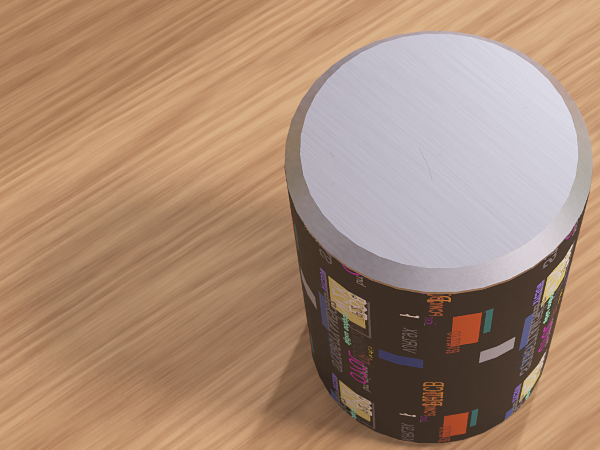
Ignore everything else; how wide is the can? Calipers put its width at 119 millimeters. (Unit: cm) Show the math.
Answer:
True size = 11.9 cm (your figure)
There's nothing to calculate: the width is 11.9 cm.
